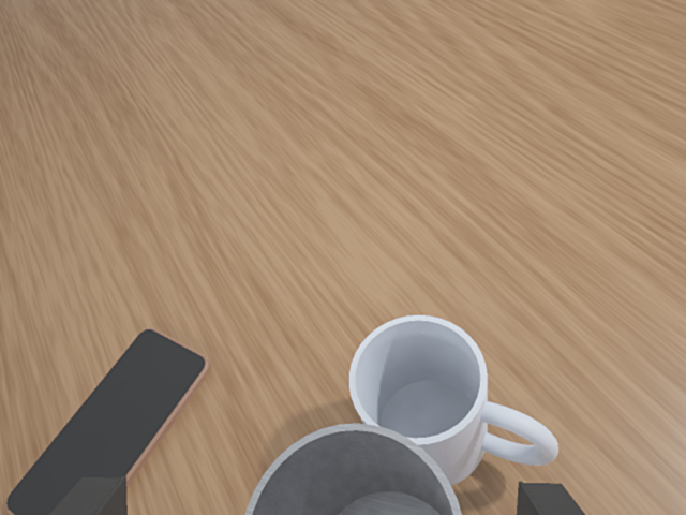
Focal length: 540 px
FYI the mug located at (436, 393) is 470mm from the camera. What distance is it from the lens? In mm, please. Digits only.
470

